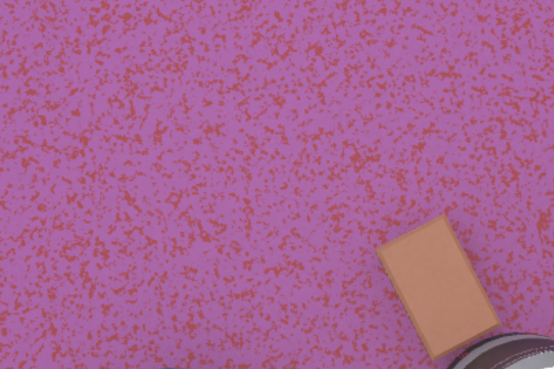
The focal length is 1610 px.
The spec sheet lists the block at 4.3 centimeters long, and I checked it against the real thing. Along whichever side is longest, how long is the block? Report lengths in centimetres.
That's given as 4.3 centimeters.

